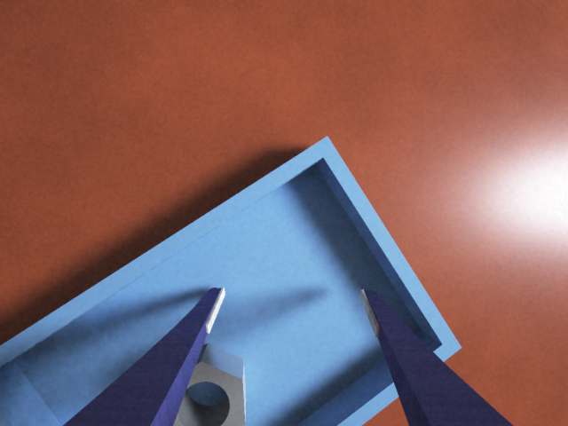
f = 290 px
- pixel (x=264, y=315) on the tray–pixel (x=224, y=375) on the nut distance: 3 centimeters
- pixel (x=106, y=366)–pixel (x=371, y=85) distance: 18.2 centimeters
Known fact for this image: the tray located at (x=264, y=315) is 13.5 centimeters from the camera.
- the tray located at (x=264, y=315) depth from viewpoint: 13.5 centimeters
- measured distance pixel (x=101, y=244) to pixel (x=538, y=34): 25.1 centimeters
